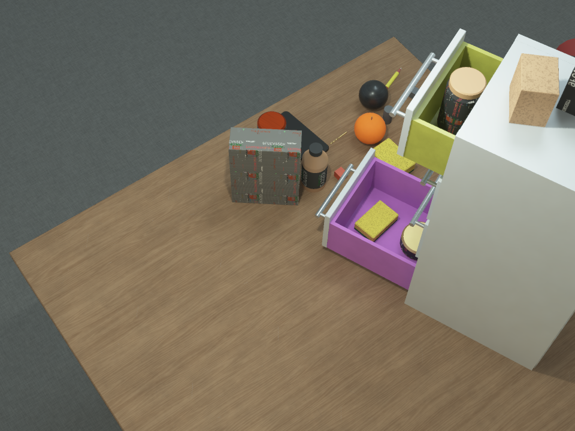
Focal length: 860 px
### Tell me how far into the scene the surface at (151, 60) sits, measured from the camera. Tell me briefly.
Estimated at 3.4 meters.

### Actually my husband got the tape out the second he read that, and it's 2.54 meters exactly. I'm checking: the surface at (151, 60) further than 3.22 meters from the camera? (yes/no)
no

